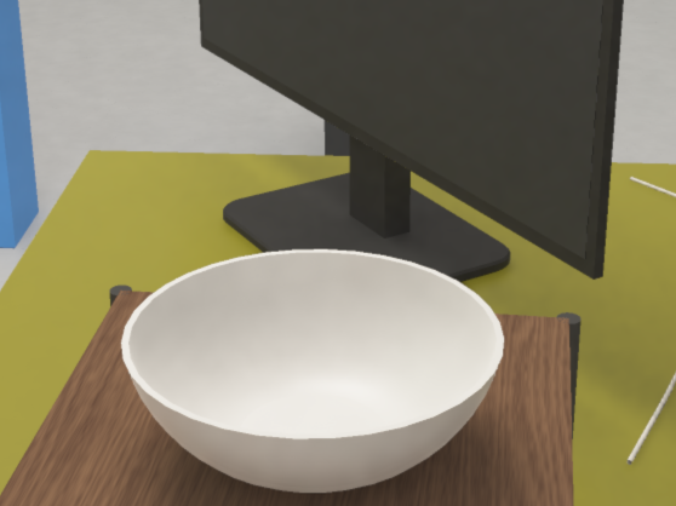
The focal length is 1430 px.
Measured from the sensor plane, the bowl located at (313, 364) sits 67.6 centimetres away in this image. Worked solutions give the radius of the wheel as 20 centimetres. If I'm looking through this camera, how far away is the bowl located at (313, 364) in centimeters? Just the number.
67.6
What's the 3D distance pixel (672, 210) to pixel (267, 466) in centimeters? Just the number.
77.8
